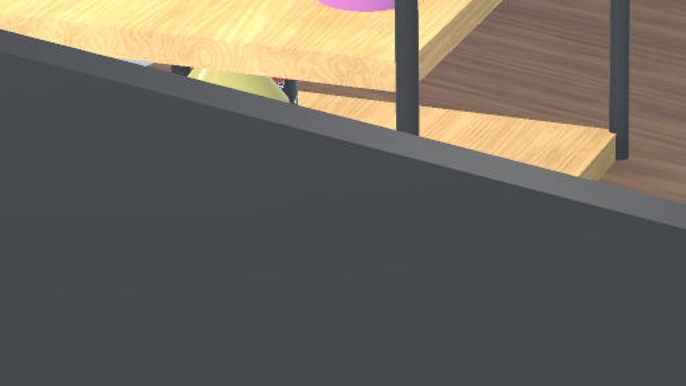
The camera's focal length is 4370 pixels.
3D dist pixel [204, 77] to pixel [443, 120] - 30 centimeters
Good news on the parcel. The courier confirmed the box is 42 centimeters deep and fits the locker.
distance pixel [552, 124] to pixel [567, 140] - 3 centimeters
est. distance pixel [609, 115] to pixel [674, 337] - 107 centimeters
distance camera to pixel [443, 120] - 270 centimeters
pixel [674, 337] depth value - 161 centimeters
